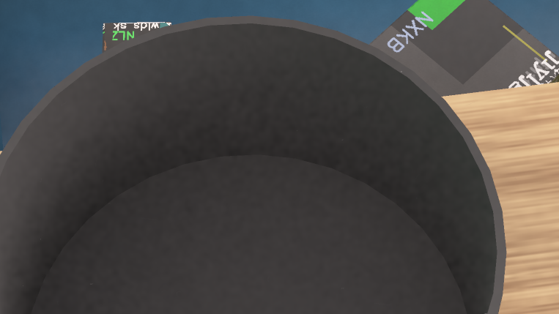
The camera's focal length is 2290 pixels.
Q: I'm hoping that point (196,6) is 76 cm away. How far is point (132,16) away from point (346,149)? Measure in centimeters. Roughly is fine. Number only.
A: 26
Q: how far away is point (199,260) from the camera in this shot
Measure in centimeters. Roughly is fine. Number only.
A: 83
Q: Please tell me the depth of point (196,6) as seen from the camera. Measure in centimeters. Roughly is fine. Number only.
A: 106
